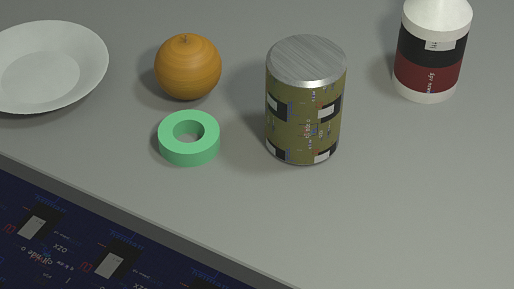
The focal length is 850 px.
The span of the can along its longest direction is 13 cm.
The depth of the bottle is 82 cm.
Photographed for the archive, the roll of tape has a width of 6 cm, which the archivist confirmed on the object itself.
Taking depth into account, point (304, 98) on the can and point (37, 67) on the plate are 33 cm apart.
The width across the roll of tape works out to 6 cm.
